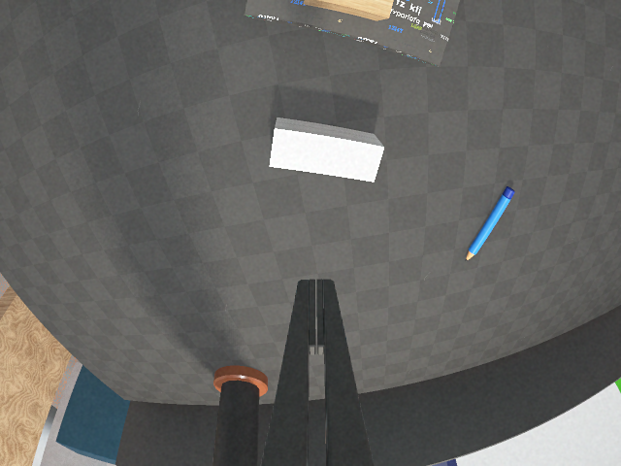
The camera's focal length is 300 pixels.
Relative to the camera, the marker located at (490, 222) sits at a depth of 28 cm.
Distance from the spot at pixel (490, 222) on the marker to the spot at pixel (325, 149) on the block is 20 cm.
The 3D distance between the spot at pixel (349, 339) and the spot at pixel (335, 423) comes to 34 cm.
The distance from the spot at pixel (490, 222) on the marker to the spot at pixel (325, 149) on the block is 20 cm.
